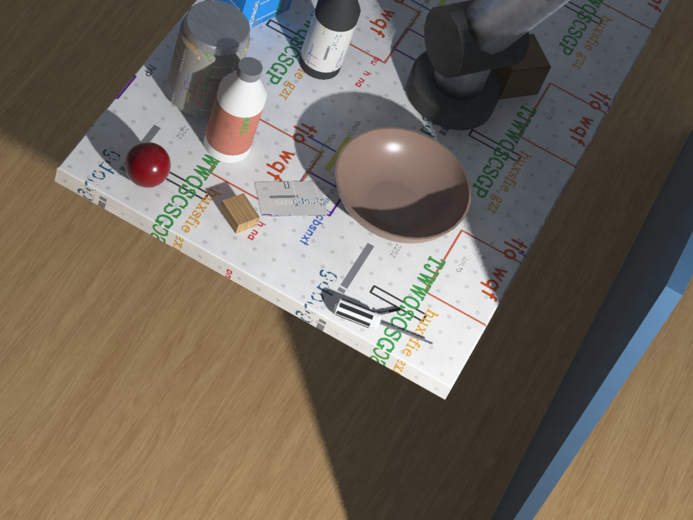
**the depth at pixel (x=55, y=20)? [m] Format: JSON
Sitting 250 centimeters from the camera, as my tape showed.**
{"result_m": 2.5}

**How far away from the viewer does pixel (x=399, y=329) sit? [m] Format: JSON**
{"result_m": 1.69}

